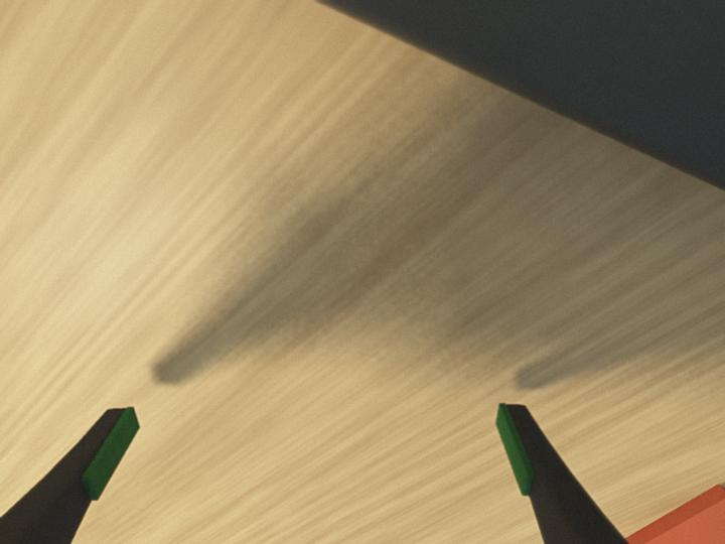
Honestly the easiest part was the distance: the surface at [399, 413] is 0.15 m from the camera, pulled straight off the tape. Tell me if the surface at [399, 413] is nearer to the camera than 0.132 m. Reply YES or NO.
NO.
